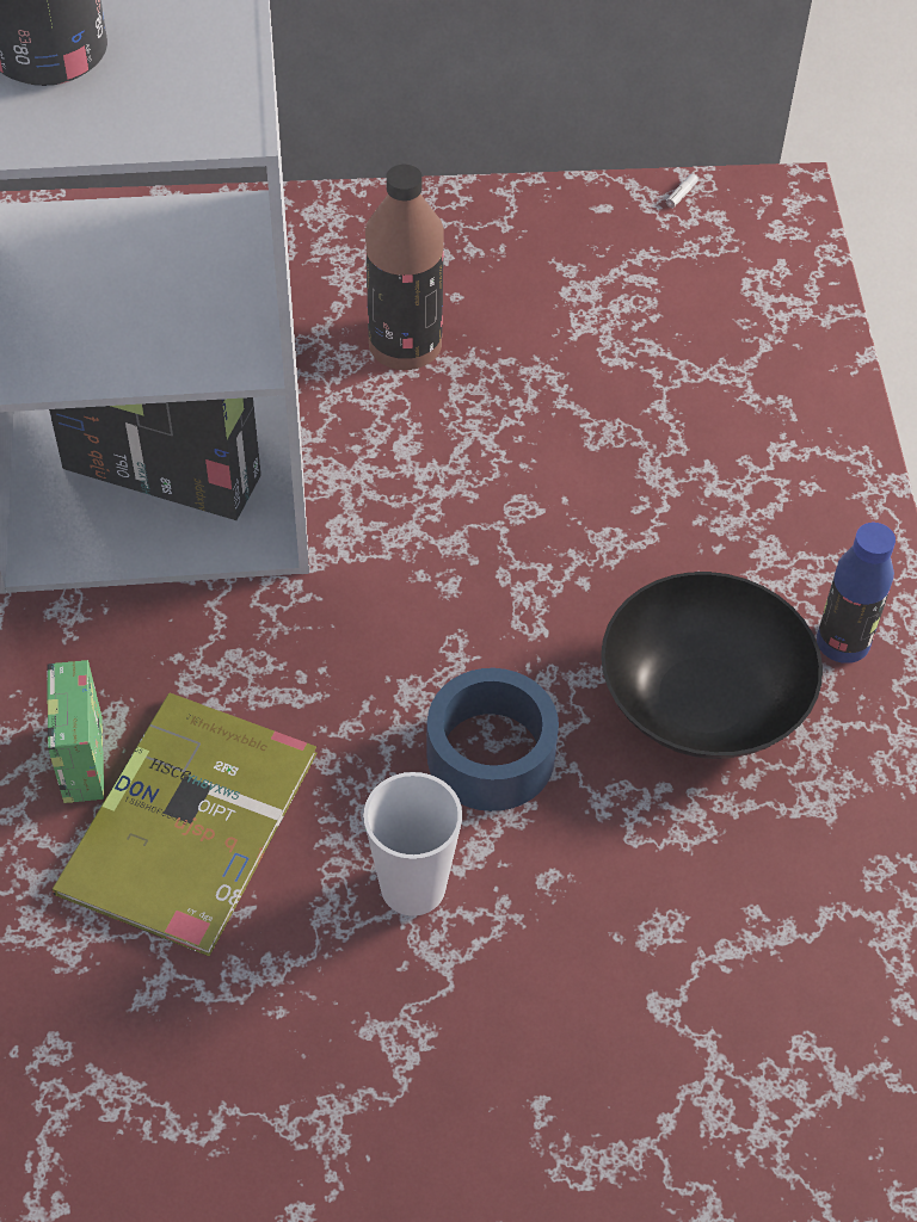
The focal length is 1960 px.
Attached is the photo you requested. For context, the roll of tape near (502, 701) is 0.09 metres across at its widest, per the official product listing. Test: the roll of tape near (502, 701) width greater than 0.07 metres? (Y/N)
Y
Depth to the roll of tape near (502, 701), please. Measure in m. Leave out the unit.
1.43
